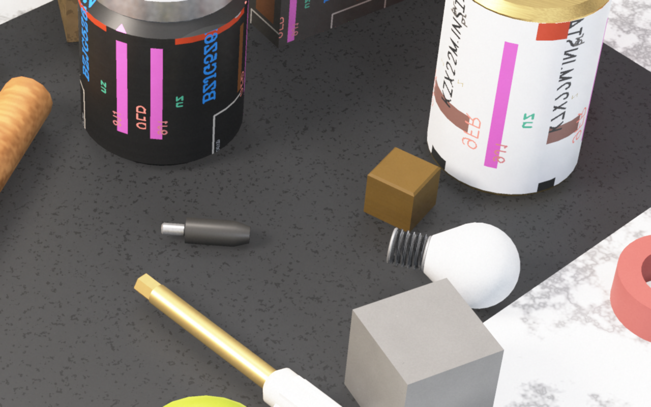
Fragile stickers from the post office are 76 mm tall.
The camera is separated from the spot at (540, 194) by 855 mm.
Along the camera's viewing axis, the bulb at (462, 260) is 771 mm out.
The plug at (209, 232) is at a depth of 805 mm.
